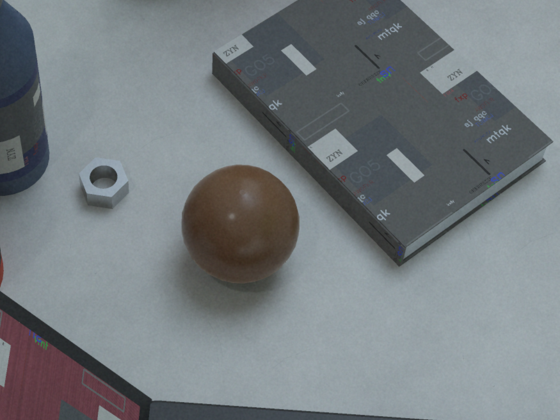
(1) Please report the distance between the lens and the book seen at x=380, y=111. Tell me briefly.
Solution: Around 881 millimeters.
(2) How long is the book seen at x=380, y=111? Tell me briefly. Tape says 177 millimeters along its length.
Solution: According to the information above, 177 millimeters.
